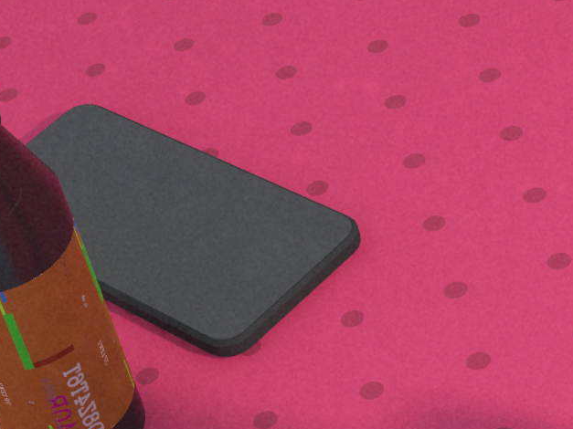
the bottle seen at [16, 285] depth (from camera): 81 centimetres
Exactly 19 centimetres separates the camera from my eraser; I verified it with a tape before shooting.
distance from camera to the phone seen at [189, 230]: 94 centimetres
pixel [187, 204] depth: 96 centimetres
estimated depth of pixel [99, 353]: 85 centimetres
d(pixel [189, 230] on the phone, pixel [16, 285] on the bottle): 14 centimetres
